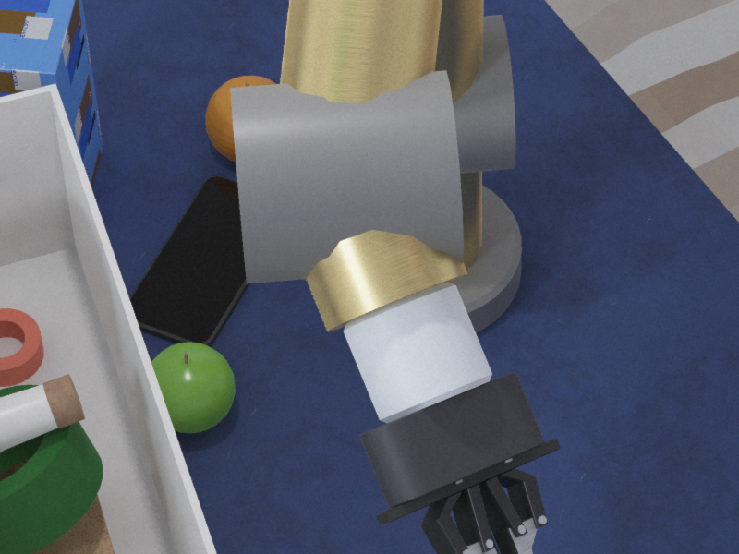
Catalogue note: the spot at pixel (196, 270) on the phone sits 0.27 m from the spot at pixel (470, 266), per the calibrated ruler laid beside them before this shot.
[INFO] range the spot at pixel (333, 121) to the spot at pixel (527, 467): 0.77 m
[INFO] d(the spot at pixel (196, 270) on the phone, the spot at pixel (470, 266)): 0.27 m
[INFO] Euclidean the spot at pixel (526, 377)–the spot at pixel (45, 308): 0.47 m
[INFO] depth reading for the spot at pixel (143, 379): 2.59 m
